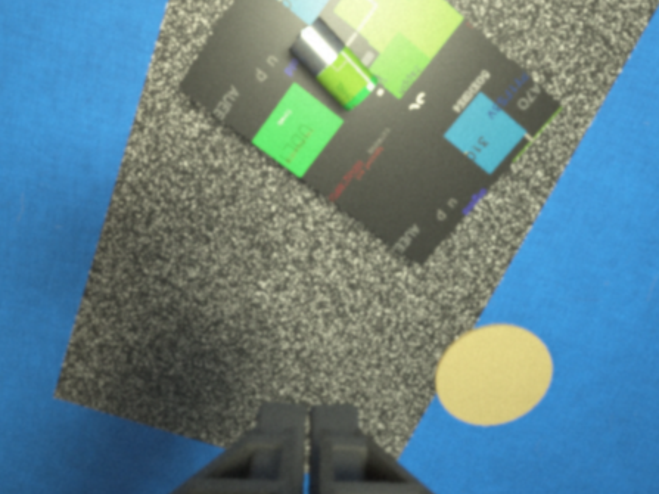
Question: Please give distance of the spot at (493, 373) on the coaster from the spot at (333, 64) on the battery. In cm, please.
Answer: Approximately 28.2 centimeters.

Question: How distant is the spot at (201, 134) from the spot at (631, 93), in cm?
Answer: Approximately 29.7 centimeters.

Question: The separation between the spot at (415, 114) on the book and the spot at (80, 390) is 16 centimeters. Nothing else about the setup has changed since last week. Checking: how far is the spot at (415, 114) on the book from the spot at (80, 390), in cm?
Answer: 16 centimeters.

